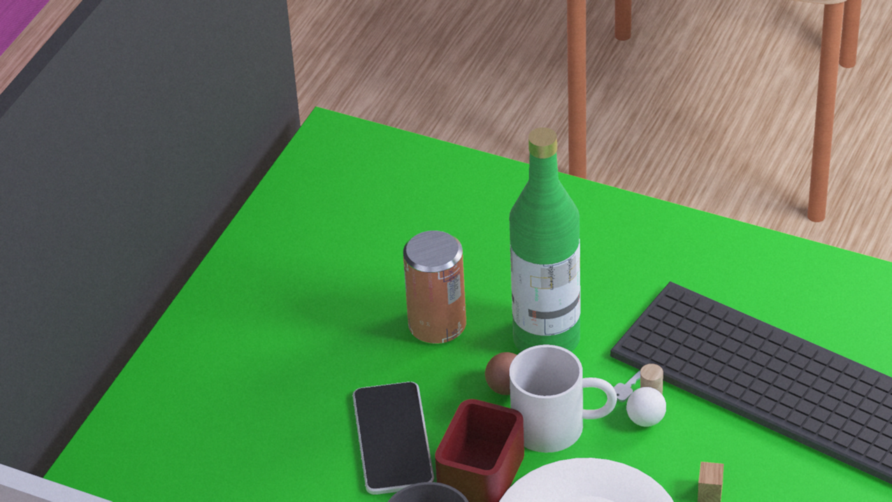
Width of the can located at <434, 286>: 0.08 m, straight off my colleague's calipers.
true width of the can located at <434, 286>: 0.08 m
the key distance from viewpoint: 3.4 m
